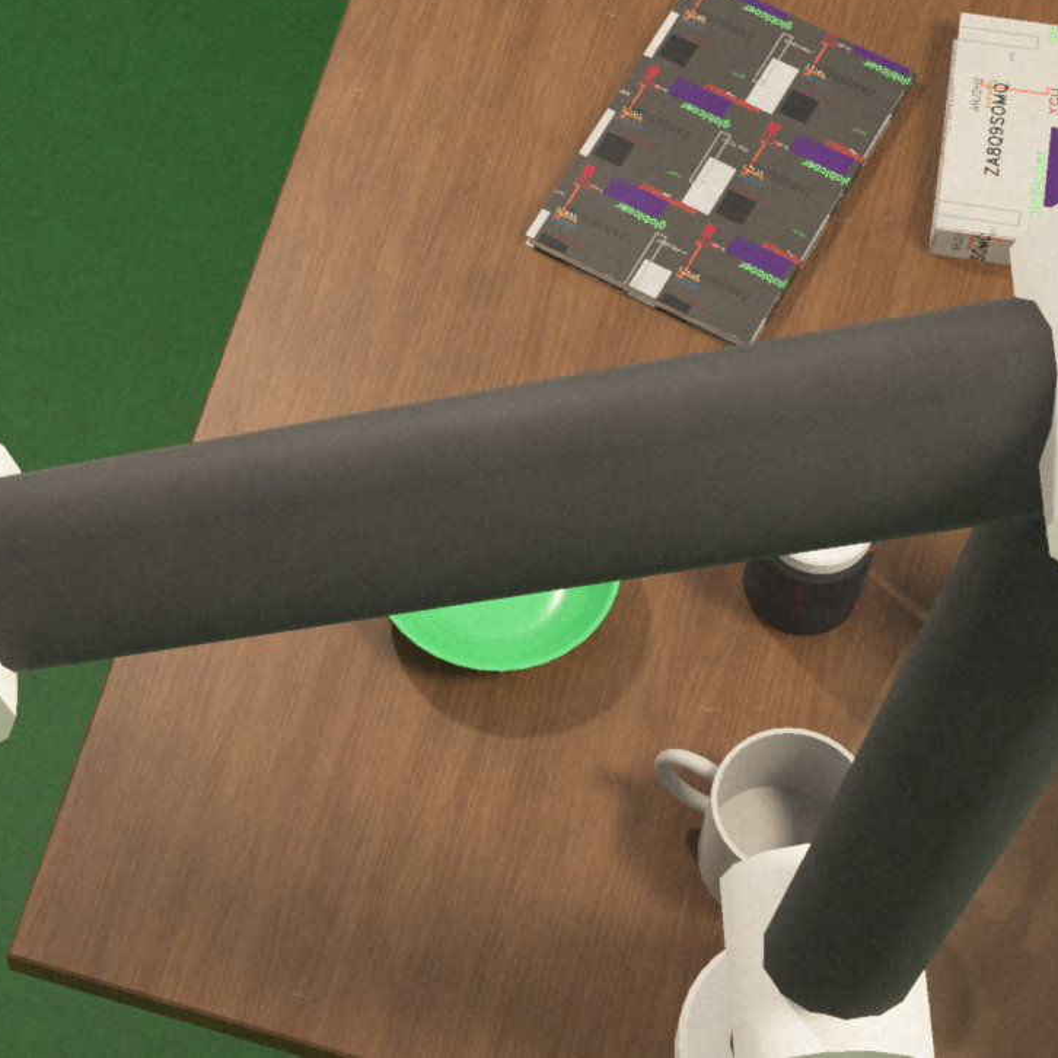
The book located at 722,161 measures 0.16 meters across.
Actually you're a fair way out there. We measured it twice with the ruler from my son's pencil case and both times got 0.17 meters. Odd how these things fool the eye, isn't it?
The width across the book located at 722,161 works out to 0.17 meters.
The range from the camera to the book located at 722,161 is 2.29 meters.
